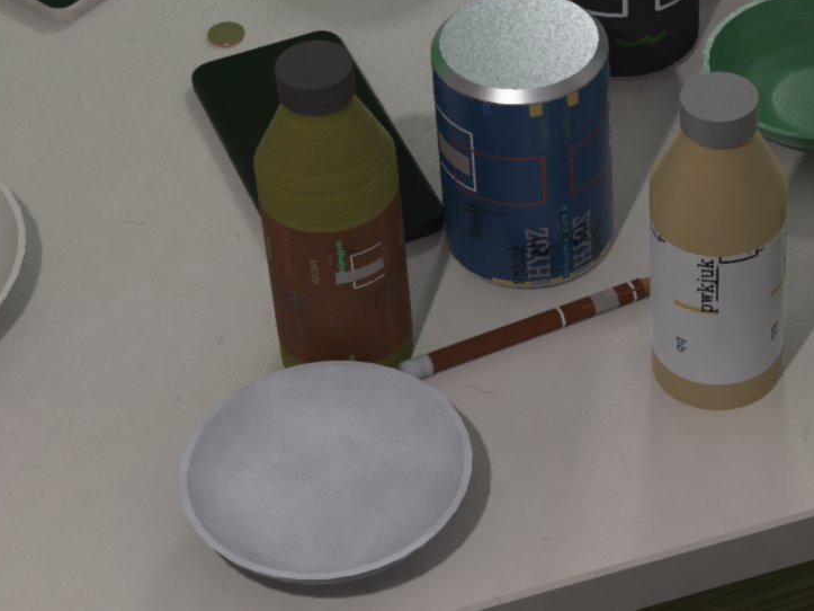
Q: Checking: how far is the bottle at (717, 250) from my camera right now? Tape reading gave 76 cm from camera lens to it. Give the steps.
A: Depth ~ 76.0 cm (as stated)
Answer: 76.0 cm
